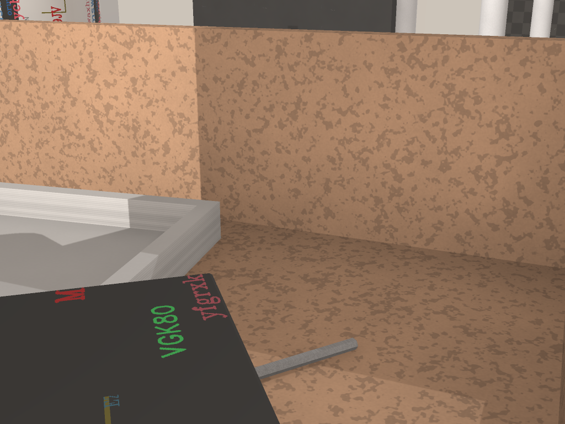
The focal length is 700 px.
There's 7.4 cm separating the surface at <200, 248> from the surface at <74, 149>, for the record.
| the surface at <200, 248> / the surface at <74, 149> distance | 7.4 cm |
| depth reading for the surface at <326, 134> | 20.2 cm |
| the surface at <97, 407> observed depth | 8.9 cm |
